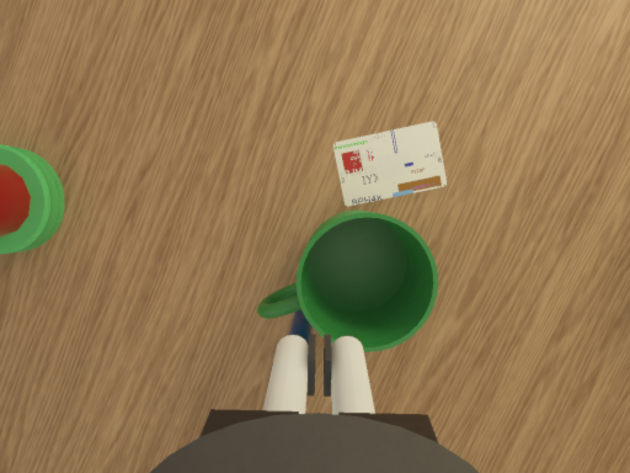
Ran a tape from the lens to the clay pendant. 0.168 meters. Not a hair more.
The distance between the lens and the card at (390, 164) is 0.314 meters.
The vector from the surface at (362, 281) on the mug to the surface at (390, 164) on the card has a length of 0.1 meters.
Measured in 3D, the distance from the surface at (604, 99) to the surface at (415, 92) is 0.151 meters.
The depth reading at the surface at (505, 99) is 0.307 meters.
